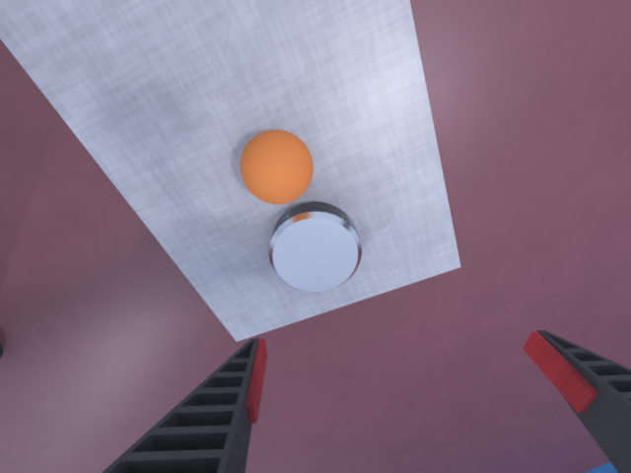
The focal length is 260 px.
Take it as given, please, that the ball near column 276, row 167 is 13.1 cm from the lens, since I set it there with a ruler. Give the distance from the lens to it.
13.1 cm
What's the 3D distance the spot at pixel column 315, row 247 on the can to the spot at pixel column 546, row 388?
31.8 cm
